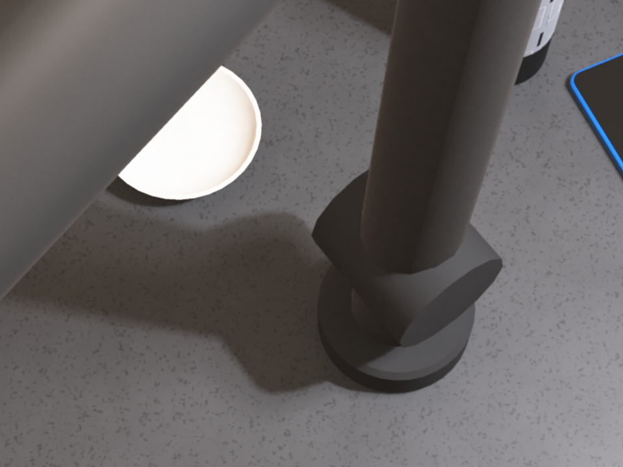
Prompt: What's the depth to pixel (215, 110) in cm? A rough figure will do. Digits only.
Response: 102

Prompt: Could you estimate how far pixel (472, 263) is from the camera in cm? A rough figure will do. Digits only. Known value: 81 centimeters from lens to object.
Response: 81

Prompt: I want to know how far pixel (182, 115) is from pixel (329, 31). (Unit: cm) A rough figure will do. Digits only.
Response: 13

